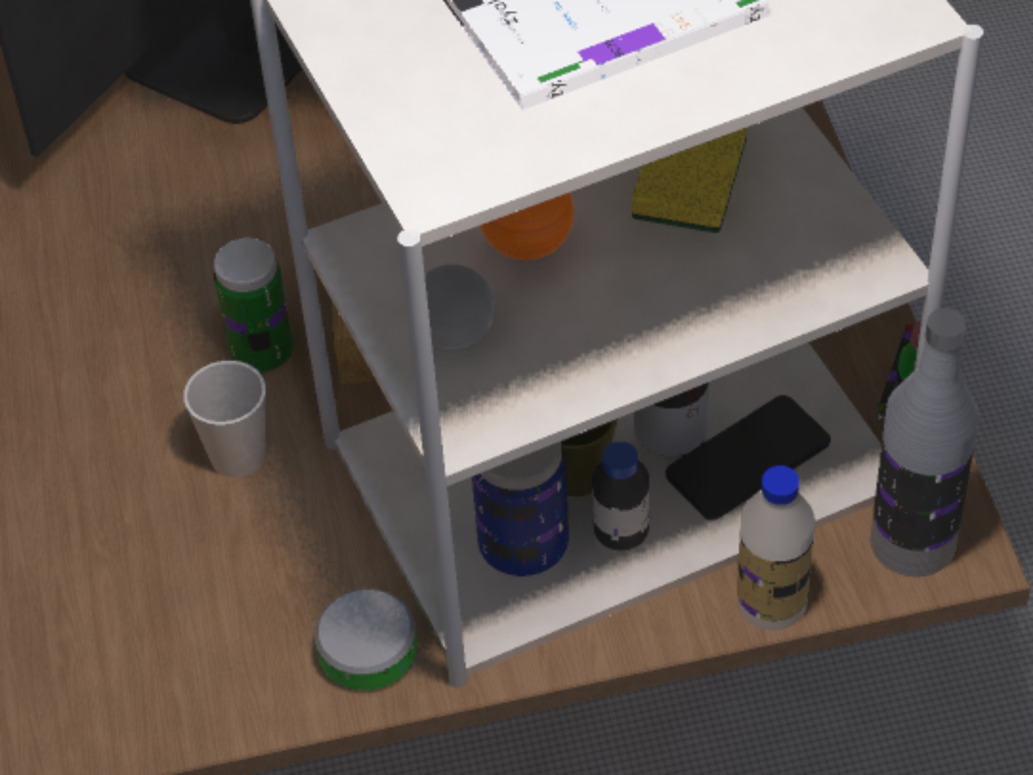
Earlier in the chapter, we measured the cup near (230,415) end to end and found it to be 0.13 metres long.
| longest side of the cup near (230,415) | 0.13 metres |
